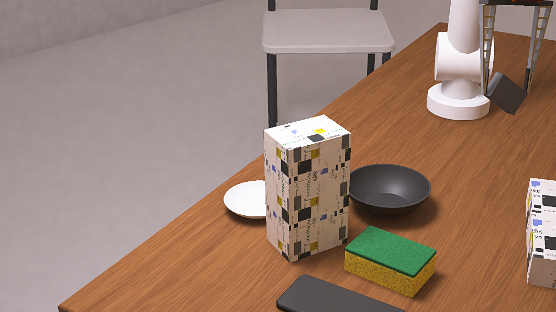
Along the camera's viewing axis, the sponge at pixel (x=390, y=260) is 0.887 m out.
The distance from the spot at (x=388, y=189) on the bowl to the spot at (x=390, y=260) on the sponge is 0.227 m.
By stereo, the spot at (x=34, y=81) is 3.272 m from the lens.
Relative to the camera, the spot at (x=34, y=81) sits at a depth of 3.272 m.
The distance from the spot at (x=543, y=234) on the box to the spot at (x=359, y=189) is 0.284 m.
